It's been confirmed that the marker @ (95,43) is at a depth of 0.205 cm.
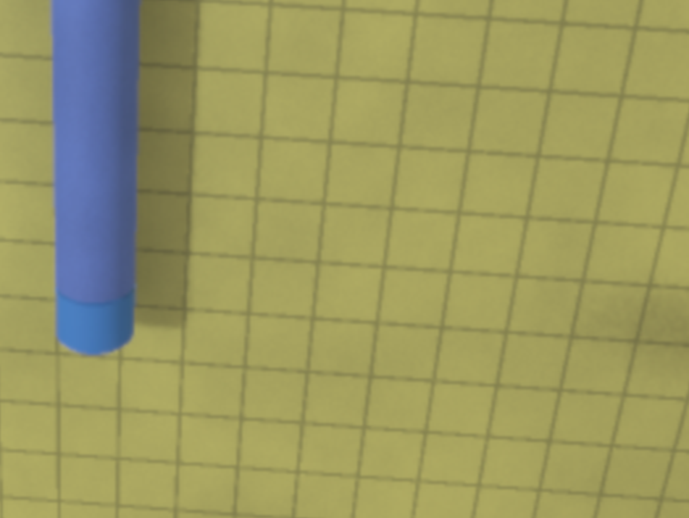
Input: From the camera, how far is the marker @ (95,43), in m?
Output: I think there's been a mix-up: it looks like 0.205 m, not 0.205 cm.
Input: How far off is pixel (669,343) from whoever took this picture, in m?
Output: That's 0.266 m.
